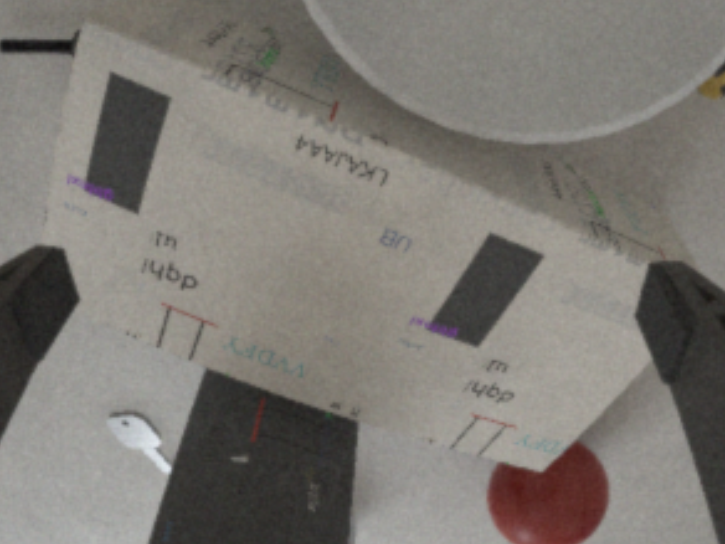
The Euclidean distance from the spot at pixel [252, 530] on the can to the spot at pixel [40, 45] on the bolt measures 0.166m.
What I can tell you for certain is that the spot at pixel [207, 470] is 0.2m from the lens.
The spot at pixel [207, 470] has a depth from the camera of 0.2m.
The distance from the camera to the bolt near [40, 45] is 0.19m.
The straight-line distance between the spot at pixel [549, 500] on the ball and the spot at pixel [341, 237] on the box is 0.163m.
